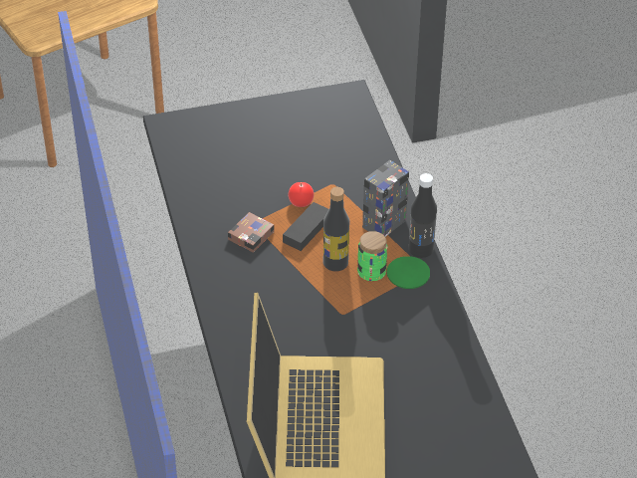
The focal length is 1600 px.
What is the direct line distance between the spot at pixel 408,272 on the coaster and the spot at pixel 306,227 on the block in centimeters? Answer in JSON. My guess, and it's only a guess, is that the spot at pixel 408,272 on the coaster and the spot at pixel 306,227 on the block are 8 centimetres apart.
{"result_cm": 27}
